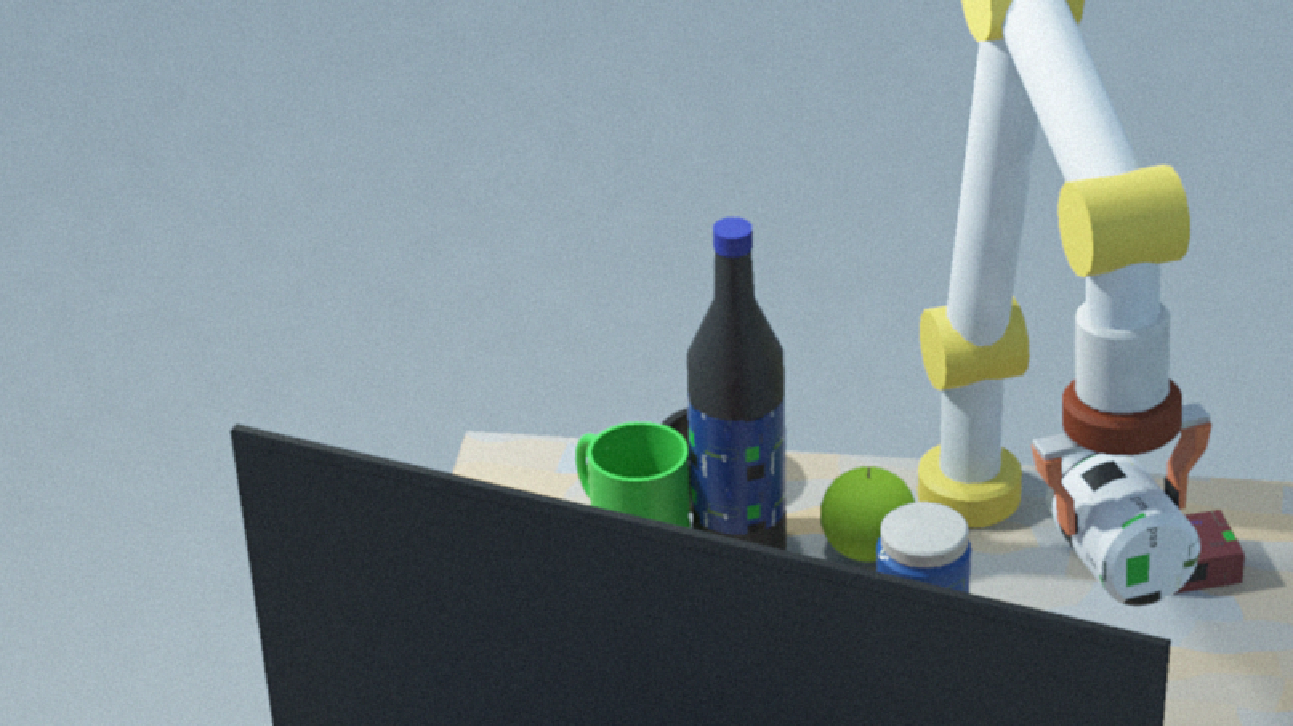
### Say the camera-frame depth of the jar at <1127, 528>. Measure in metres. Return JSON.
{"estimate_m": 2.32}

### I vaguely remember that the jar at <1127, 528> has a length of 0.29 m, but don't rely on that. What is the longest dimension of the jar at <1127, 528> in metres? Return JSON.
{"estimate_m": 0.13}

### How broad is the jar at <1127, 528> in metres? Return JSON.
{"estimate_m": 0.07}

